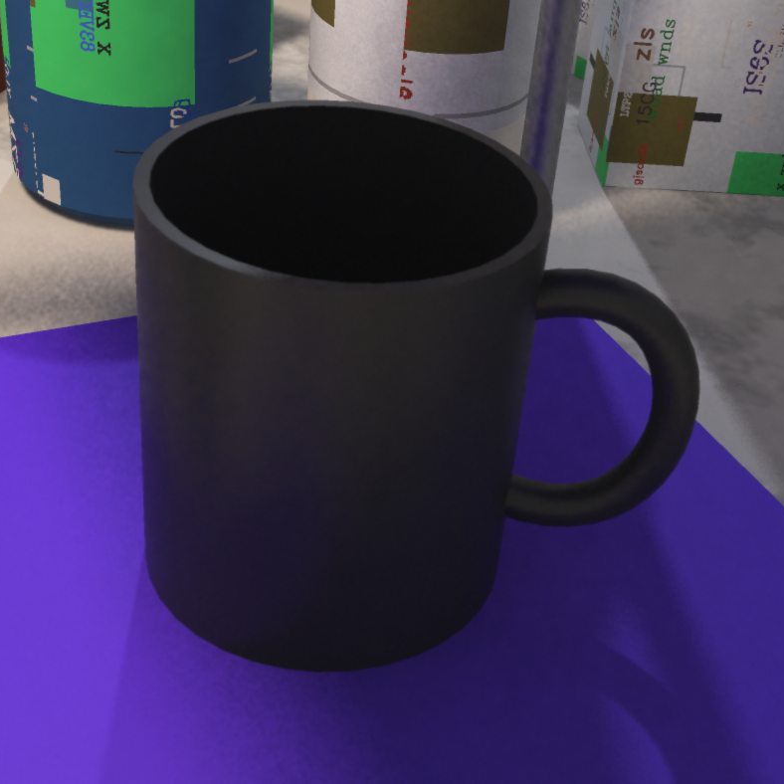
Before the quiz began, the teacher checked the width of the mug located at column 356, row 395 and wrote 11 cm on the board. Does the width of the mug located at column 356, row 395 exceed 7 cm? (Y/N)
Y
